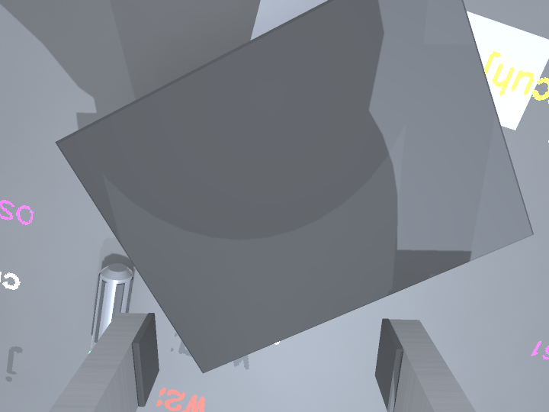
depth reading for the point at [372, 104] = 10 cm
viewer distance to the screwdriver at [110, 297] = 18.8 cm
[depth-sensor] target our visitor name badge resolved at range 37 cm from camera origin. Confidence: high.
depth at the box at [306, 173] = 10.5 cm
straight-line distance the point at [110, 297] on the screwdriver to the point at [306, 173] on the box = 13.4 cm
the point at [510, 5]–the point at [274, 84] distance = 13.8 cm
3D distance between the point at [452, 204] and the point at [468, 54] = 4 cm
